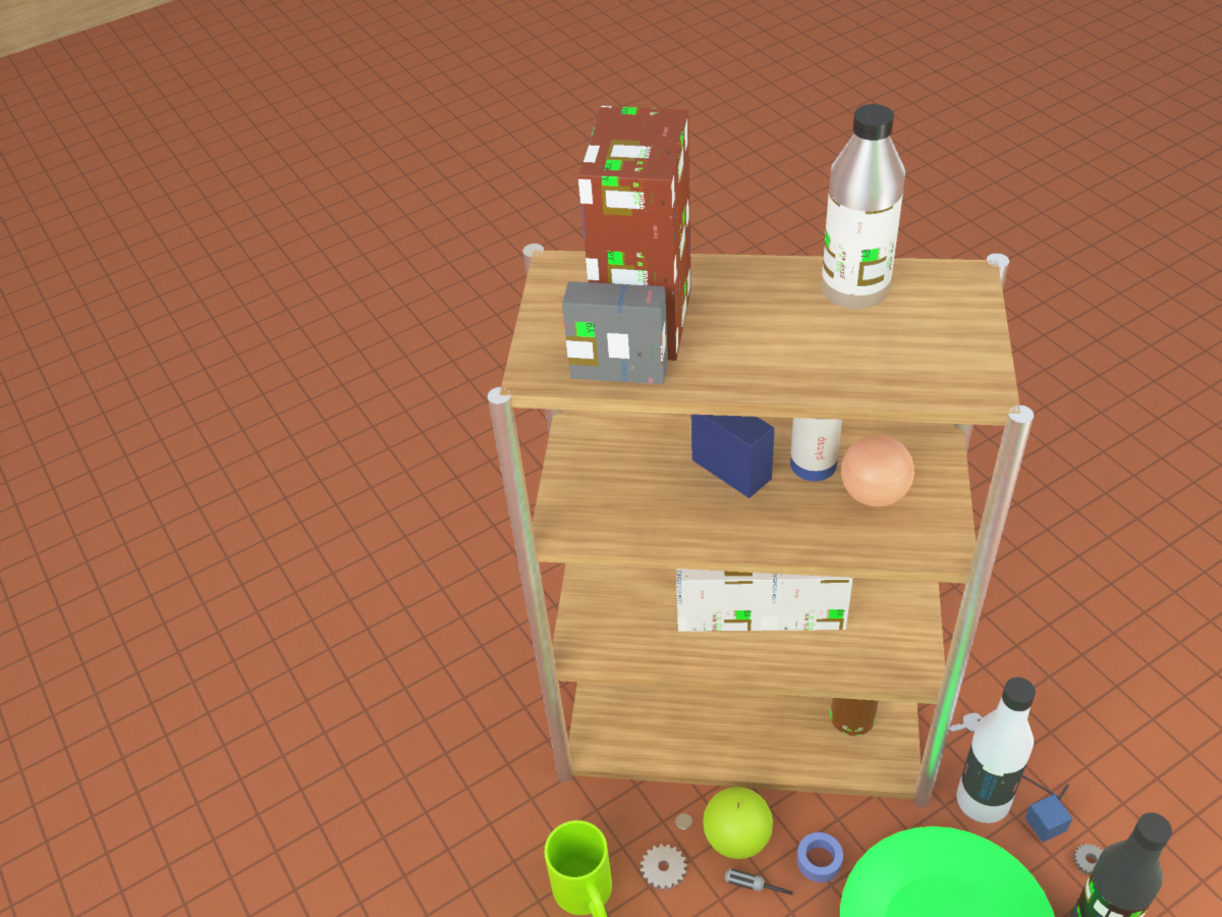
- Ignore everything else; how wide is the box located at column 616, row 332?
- 8cm
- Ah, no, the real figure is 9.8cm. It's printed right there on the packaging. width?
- 9.8cm
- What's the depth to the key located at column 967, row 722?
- 183.5cm
